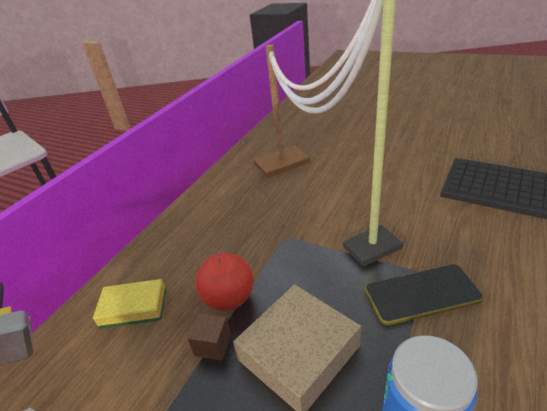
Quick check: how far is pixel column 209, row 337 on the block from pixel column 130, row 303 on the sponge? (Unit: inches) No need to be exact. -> Straight line: 6 inches.
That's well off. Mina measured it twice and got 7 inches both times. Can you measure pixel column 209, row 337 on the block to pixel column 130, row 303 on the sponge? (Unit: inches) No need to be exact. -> It comes to 7 inches.
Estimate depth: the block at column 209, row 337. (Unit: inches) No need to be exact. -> The depth is 23 inches.
